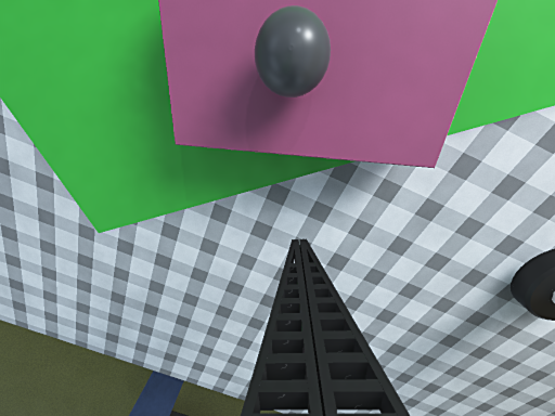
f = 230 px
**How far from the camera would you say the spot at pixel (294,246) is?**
145 millimeters.

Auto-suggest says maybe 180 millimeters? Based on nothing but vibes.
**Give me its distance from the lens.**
145 millimeters.

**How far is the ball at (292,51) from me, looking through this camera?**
110 millimeters.

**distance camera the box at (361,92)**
152 millimeters.

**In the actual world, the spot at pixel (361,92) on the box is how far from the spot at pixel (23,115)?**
324 millimeters.

